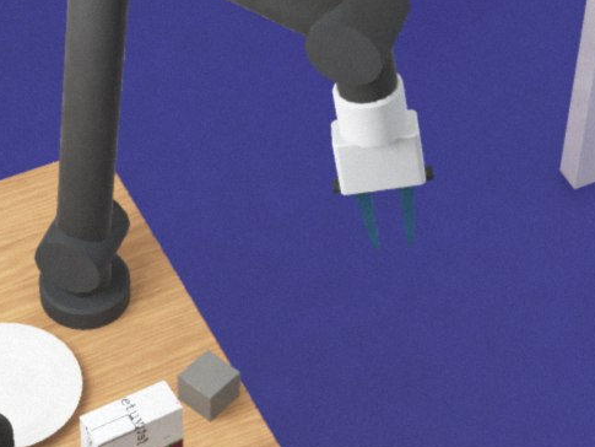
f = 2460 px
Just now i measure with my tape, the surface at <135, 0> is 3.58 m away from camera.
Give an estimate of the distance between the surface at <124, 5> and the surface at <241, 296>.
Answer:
The distance from the surface at <124, 5> to the surface at <241, 296> is 1.23 m.
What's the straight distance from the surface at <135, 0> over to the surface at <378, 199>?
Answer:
The direct distance between the surface at <135, 0> and the surface at <378, 199> works out to 0.51 m.
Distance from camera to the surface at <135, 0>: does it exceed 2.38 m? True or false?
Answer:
True.
